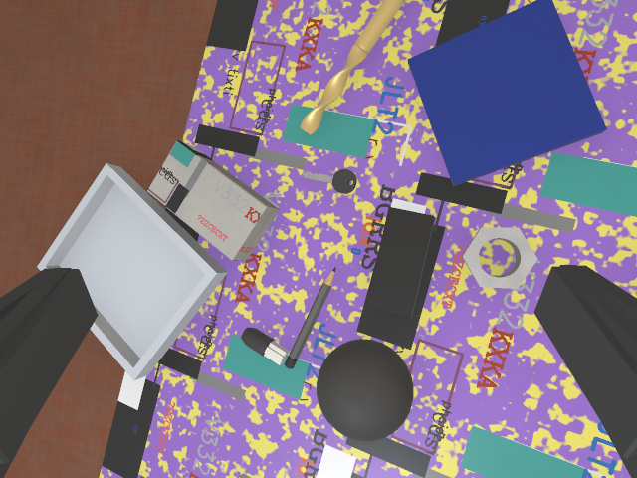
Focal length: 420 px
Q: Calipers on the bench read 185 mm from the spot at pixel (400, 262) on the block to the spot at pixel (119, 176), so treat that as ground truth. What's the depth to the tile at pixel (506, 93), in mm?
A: It's 207 mm away.
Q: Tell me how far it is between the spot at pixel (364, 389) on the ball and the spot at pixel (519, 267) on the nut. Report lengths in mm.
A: I get 91 mm.
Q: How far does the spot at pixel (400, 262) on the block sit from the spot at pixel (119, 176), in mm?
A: According to the information above, 185 mm.
